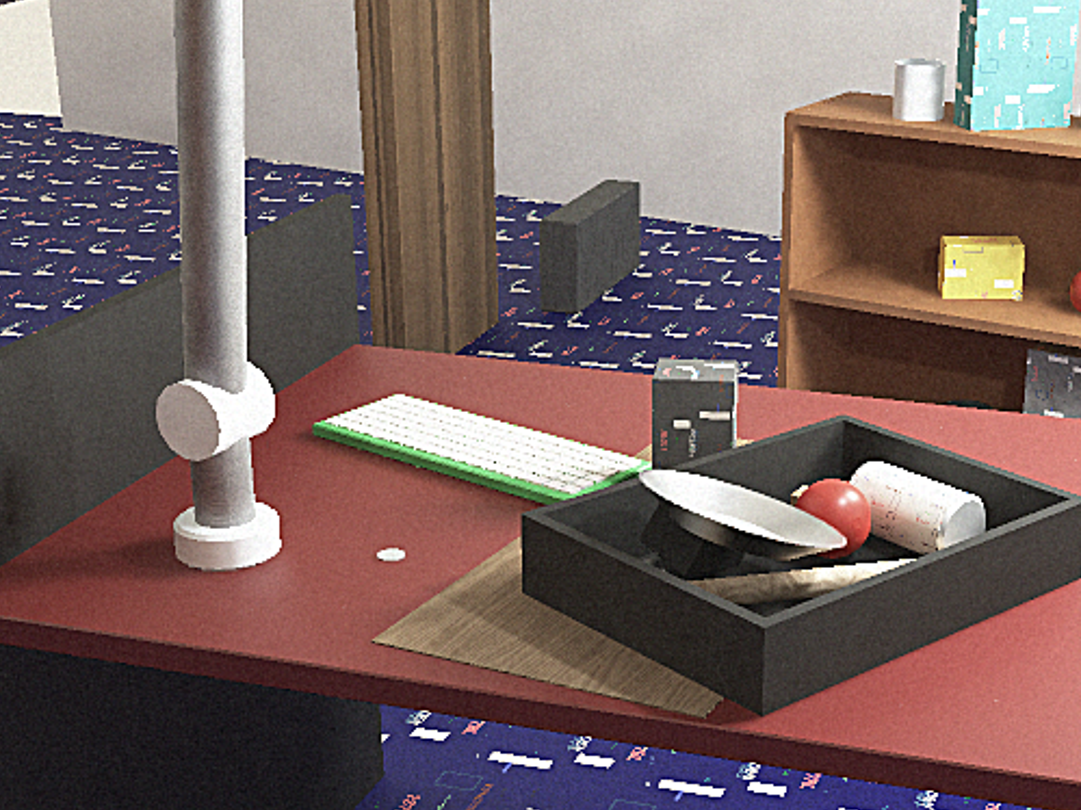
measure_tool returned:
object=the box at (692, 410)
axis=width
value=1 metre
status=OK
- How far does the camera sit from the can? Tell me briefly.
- The depth is 1.71 metres.
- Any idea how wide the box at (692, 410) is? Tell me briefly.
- 1 metre can't be right. It looks like about 0.08 metres.
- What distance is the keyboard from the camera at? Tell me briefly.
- Around 1.95 metres.
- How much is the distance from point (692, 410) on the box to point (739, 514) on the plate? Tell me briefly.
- About 0.18 metres apart.
